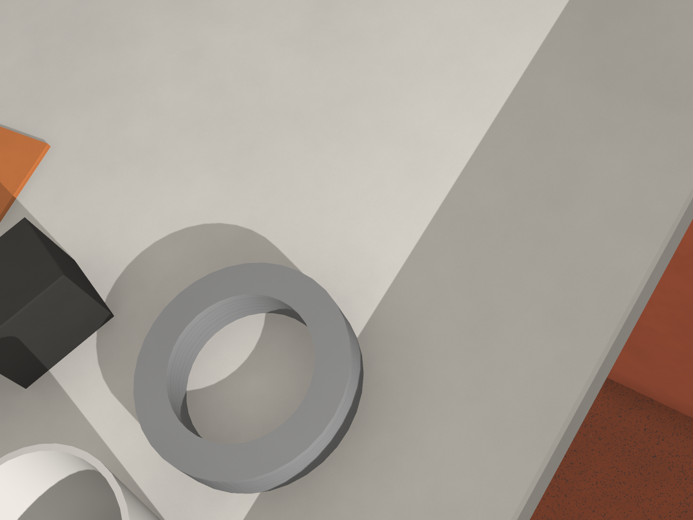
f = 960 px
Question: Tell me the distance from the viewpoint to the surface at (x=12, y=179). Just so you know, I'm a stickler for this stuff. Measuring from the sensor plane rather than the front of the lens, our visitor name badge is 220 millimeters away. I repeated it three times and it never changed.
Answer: 583 millimeters.

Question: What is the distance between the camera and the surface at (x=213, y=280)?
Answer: 487 millimeters.

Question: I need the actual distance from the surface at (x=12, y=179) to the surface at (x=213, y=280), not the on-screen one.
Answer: 176 millimeters.

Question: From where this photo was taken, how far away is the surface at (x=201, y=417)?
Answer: 482 millimeters.

